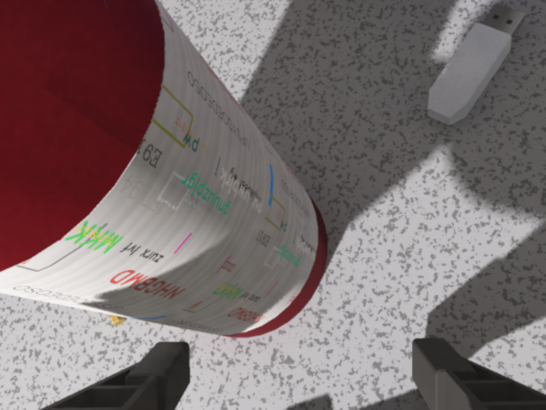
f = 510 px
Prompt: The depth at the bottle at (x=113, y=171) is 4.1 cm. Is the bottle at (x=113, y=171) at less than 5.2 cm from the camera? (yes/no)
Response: Yes.

